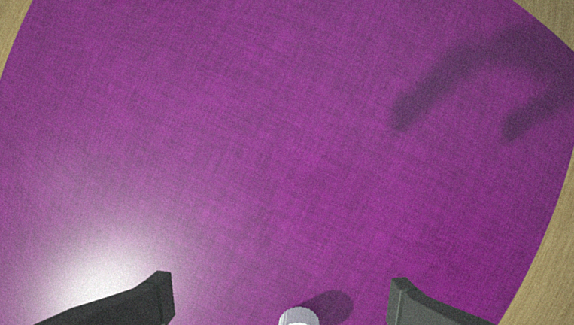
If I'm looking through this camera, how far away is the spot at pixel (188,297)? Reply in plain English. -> It's 280 millimetres away.
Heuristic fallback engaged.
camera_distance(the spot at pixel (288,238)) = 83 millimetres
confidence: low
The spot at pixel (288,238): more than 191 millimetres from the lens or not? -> yes
